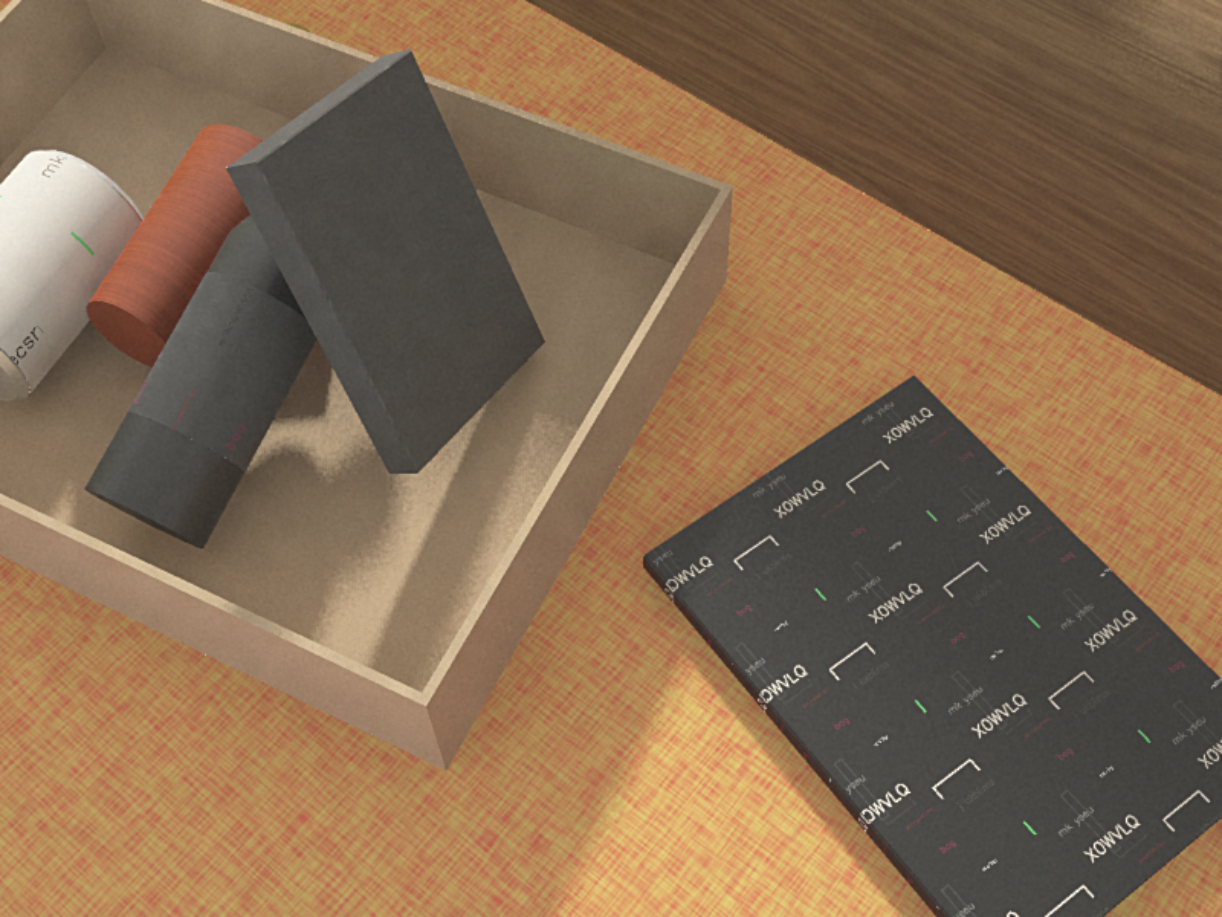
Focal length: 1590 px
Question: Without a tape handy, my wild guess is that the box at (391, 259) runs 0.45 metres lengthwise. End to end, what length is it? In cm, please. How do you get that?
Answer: Distance ≈ 72.9 cm
Edges: (316, 105), (479, 409)
Apparent span = √((479 − 316)² + (409 − 105)²) = 345 px
Real span = distance × apparent span / focal length = 72.9 × 345 / 1590 = 15.8 cm
